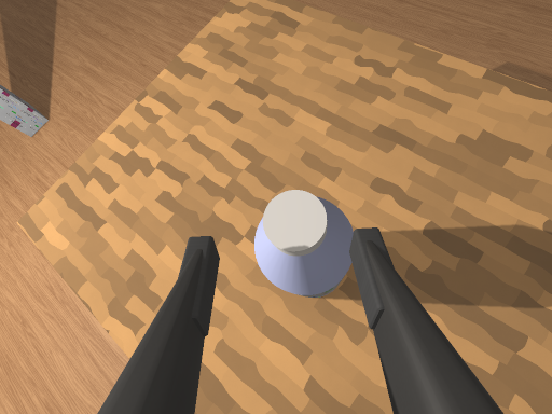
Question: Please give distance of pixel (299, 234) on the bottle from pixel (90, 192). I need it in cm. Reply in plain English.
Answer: Measured point to point, pixel (299, 234) on the bottle and pixel (90, 192) are 35.6 cm apart.

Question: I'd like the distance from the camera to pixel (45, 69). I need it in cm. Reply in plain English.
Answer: The scene depth at pixel (45, 69) is 151.4 cm.

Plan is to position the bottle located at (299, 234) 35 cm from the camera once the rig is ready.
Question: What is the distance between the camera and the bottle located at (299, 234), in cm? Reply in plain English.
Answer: The camera sees the bottle located at (299, 234) at a depth of 12.4 cm.

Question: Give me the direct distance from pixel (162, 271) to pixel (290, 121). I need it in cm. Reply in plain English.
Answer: A string stretched from pixel (162, 271) to pixel (290, 121) would measure 23.8 cm.

